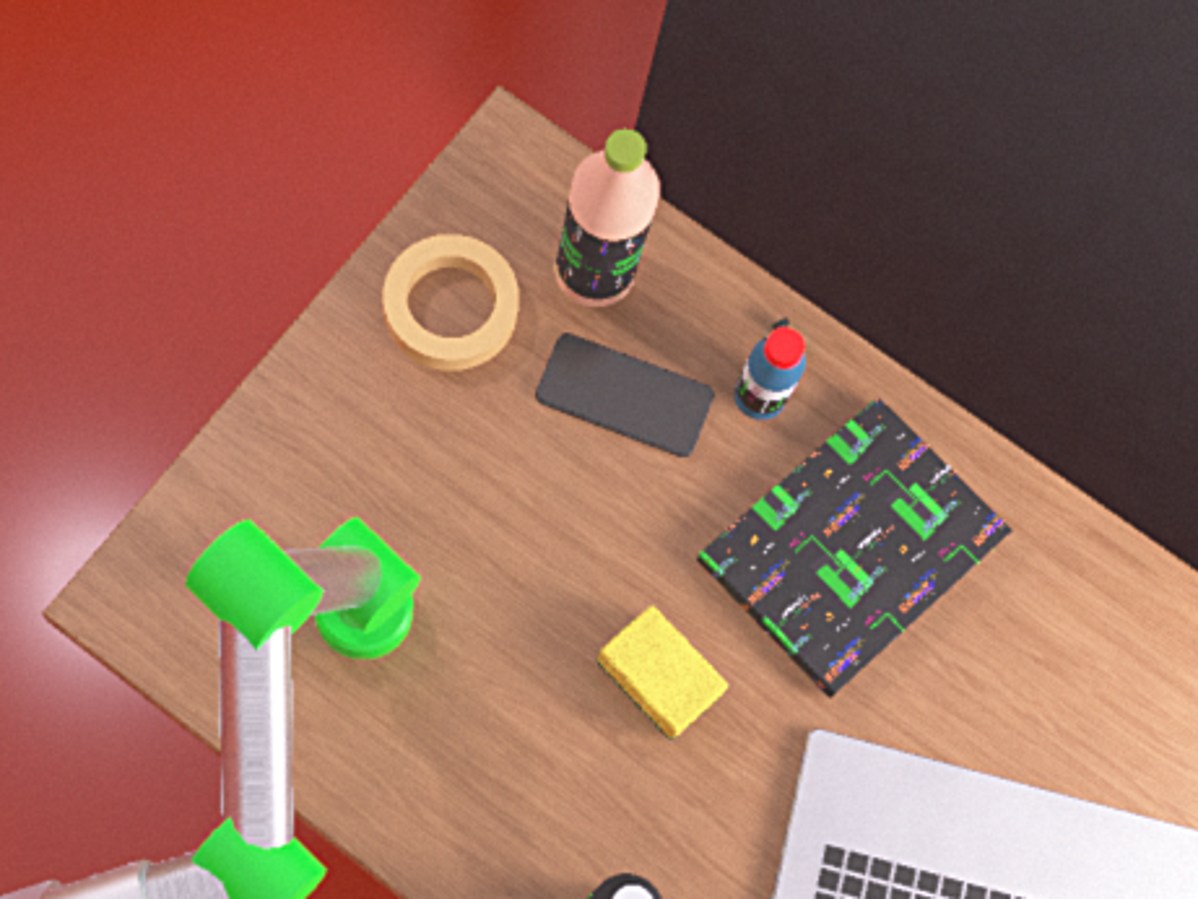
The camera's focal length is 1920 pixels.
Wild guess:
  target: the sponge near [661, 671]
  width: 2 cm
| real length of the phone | 14 cm |
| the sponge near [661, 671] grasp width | 9 cm |
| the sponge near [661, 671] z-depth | 152 cm |
